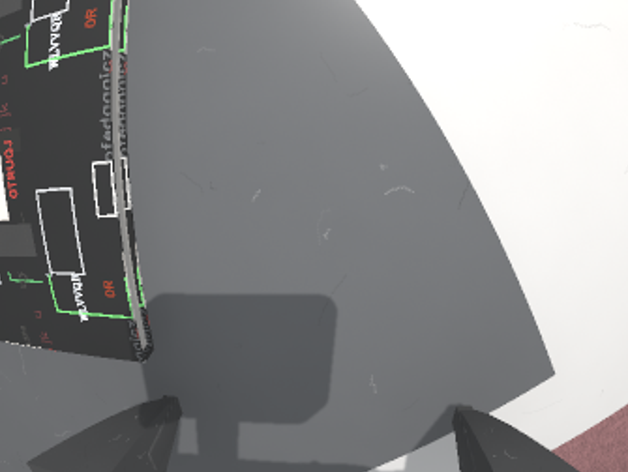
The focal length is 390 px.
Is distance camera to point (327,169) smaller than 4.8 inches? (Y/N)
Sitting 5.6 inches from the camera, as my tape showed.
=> N
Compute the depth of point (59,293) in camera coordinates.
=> 5.9 inches
